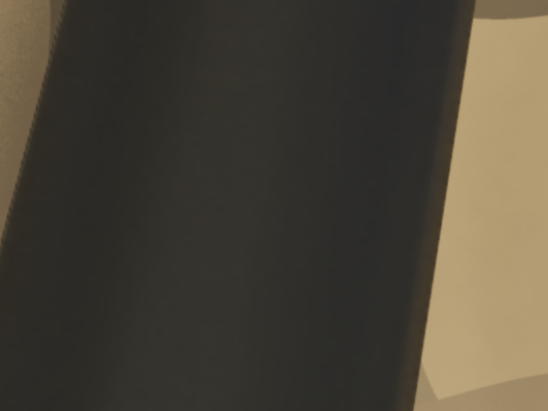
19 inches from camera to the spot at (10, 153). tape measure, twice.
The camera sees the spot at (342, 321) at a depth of 8 inches.
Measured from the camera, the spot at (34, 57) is 19 inches away.
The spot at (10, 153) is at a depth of 19 inches.
